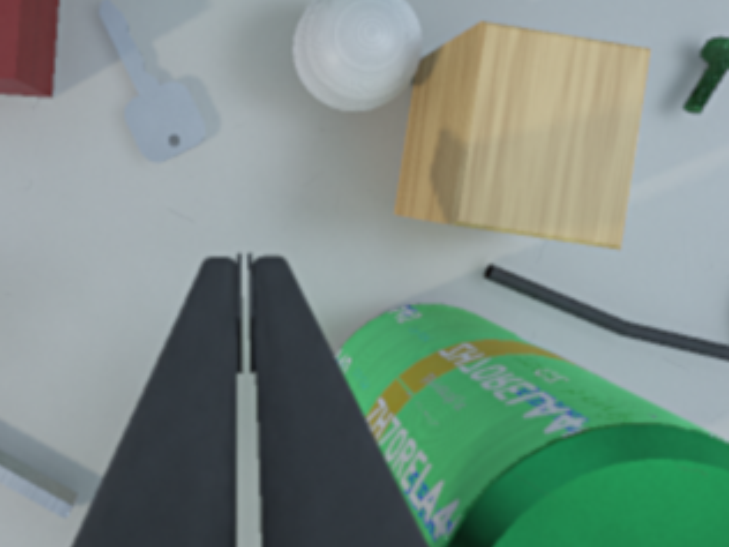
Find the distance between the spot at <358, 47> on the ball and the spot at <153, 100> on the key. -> 7 cm
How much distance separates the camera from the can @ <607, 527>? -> 11.4 cm
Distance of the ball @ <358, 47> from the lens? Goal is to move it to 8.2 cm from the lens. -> 16.3 cm
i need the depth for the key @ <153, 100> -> 18.3 cm
